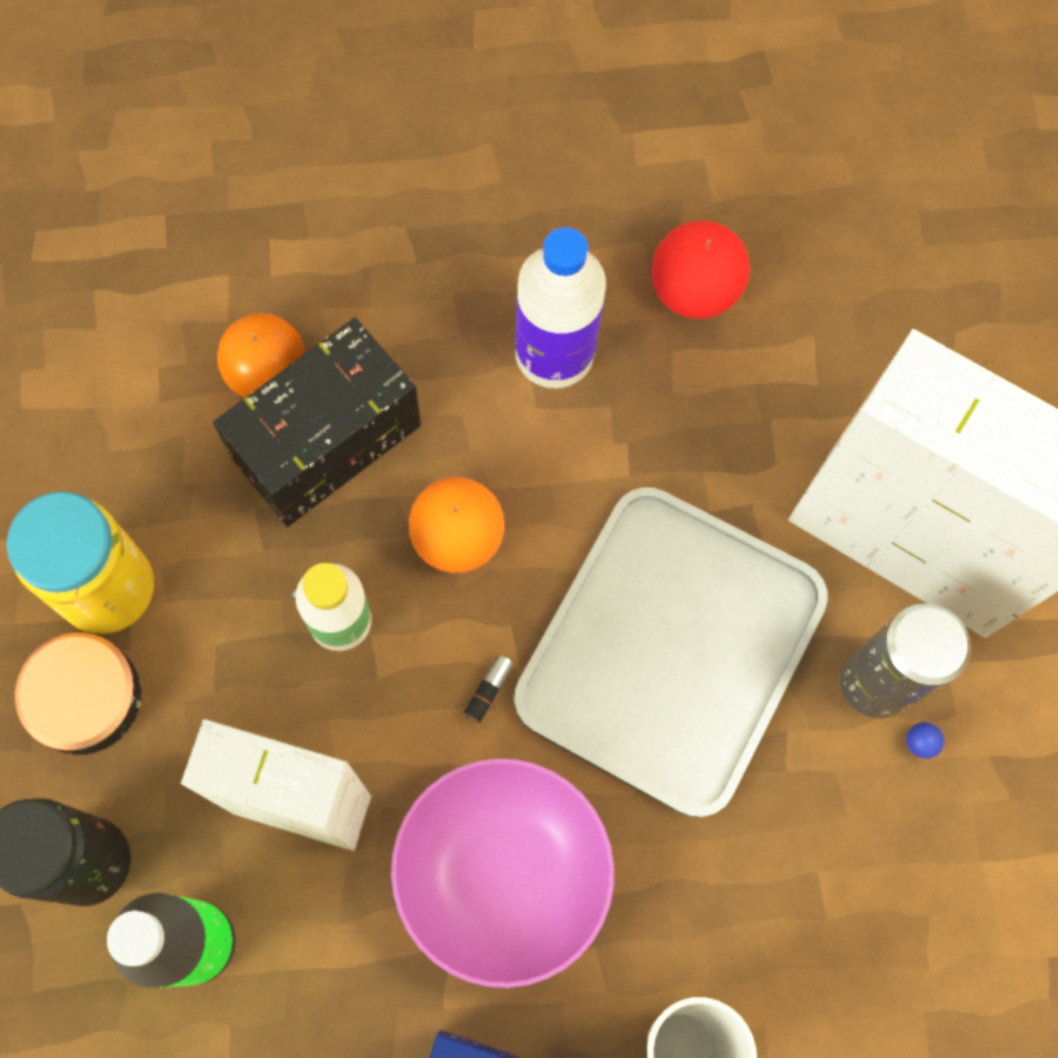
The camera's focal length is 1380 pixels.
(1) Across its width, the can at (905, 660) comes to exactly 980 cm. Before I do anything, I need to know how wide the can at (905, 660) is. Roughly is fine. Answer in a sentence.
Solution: That 980 cm doesn't fit this picture. I'd estimate 5 cm.
